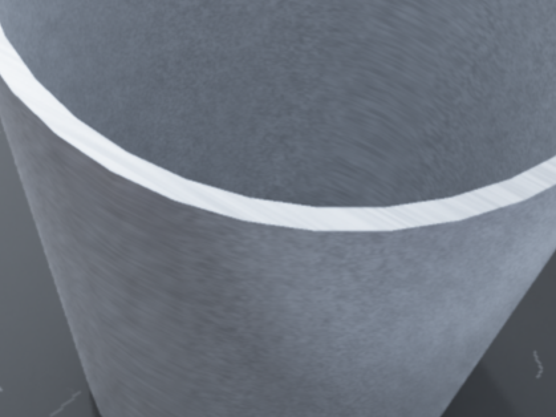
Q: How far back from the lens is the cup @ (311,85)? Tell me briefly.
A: 0.277 meters from the camera.
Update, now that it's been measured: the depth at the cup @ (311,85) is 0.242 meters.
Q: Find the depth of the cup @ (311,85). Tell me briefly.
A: The depth is 0.242 meters.
